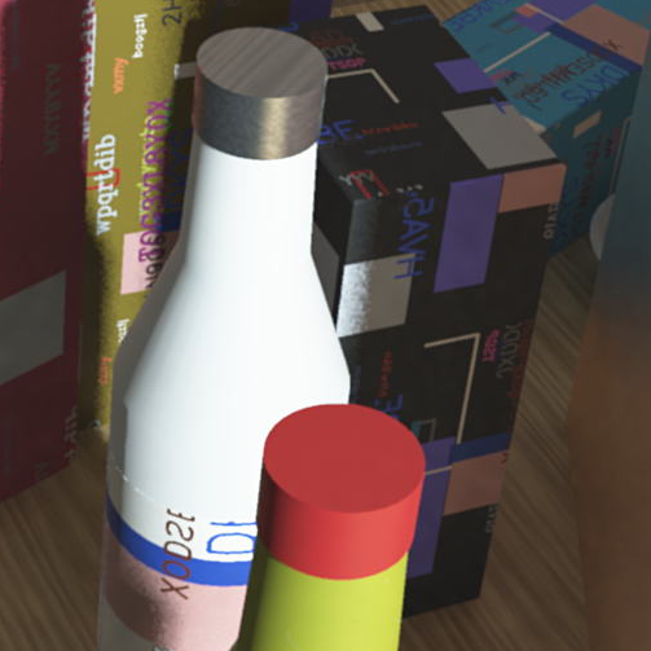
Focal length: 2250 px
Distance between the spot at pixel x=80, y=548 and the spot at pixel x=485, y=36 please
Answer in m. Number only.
0.261

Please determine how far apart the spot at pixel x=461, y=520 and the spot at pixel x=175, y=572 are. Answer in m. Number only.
0.133

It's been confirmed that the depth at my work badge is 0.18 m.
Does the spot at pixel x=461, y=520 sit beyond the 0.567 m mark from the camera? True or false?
true

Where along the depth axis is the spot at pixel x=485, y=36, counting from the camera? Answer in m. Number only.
0.847

